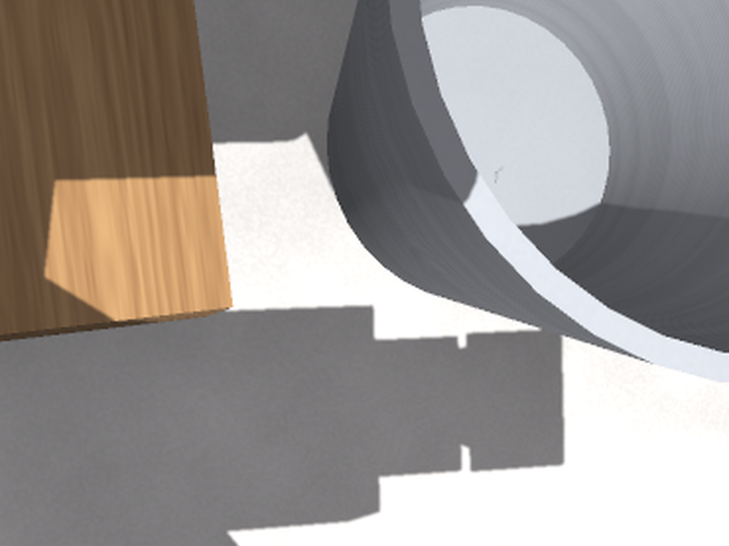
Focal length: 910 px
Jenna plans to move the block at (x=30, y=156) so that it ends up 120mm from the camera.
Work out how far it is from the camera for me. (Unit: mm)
Somewhere near 115mm.
